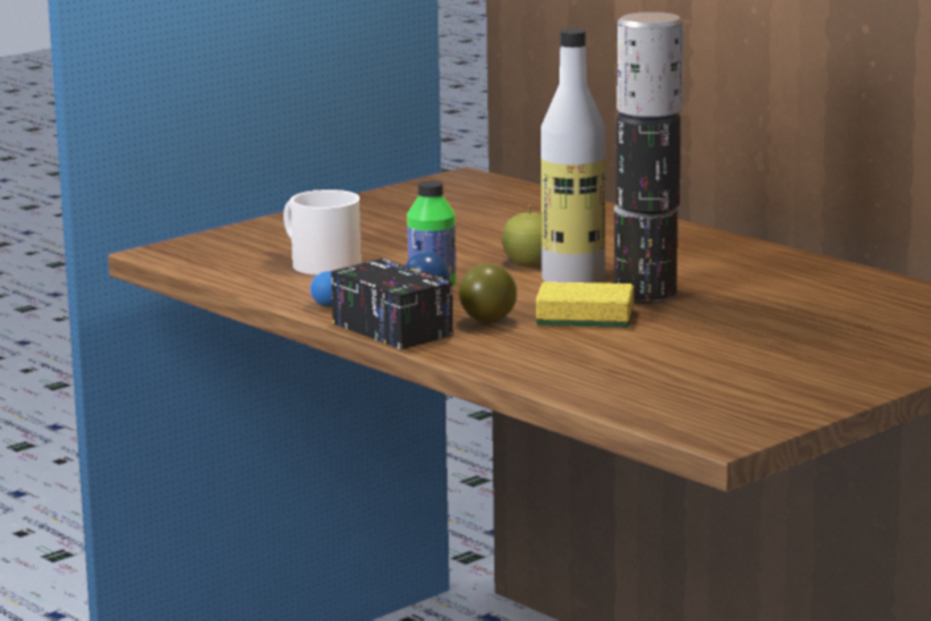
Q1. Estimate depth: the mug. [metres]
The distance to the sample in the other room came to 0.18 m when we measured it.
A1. 3.01

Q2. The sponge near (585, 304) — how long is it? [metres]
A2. 0.11

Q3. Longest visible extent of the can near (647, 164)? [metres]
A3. 0.11

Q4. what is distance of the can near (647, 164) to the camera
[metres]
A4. 2.82

